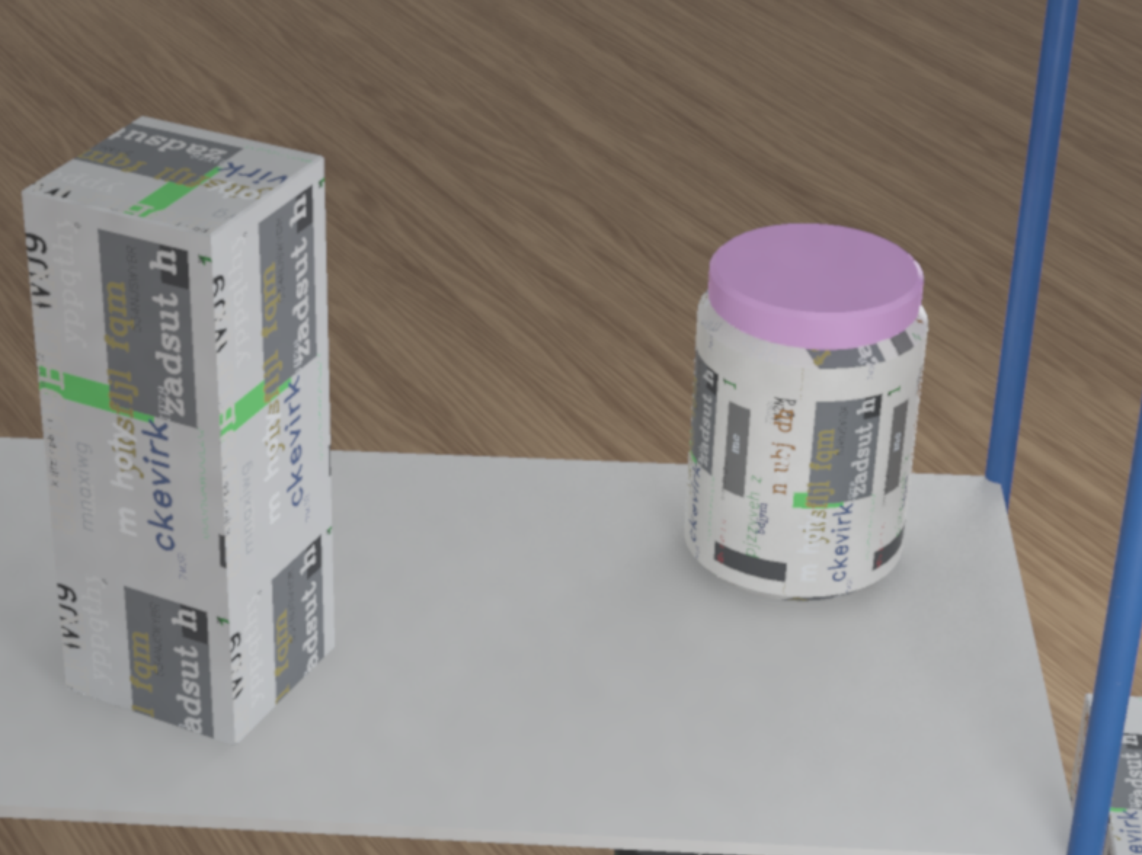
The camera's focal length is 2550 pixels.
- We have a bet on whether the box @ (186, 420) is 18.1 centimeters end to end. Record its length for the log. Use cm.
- 21.2 centimeters
